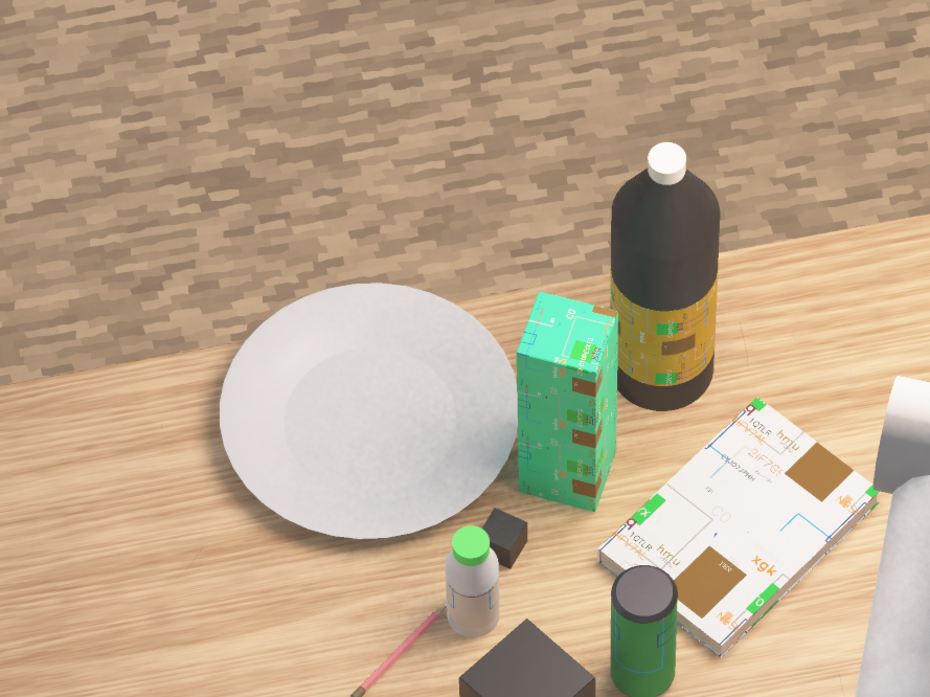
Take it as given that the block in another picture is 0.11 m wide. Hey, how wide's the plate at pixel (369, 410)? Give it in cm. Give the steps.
Depth ≈ 420.0 cm
Endpoints: (219, 416), (517, 405)
Apparent size = √((517 − 219)² + (416 − 405)²) = 298 px
Focal length ≈ 5020 px
True size = depth × apparent size / focal length = 420.0 × 298 / 5020 = 24.9 cm
